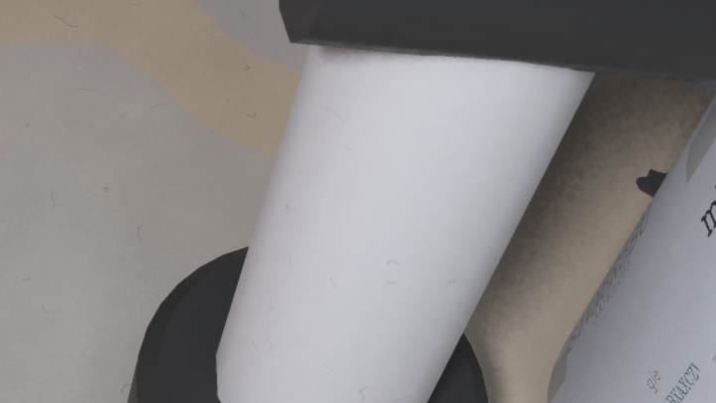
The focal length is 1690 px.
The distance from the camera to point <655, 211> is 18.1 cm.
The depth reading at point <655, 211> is 18.1 cm.
